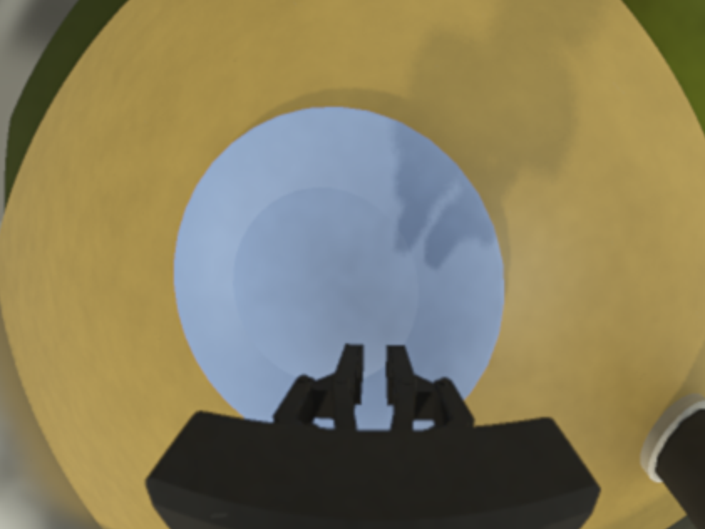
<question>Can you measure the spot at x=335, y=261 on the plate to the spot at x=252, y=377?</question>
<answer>The distance is about 11.7cm.</answer>
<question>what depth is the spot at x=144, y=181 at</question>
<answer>Roughly 26.6cm from the viewpoint.</answer>
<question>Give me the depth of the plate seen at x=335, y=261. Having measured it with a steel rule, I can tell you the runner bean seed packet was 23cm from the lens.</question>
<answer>The depth is 21.2cm.</answer>
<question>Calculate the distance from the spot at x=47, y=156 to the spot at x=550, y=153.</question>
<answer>I'd say 72.2cm.</answer>
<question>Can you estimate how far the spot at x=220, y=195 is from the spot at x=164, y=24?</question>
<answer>Just about 27.5cm.</answer>
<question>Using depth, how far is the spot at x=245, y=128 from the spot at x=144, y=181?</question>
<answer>~13.4cm</answer>
